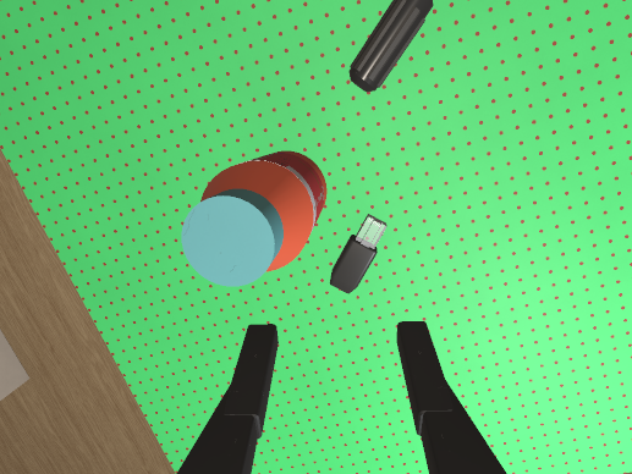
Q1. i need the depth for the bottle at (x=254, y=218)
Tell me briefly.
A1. Estimated at 11.4 centimetres.

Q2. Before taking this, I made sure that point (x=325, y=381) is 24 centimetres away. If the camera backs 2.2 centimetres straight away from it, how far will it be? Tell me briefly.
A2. It works out to 26.2 centimetres.

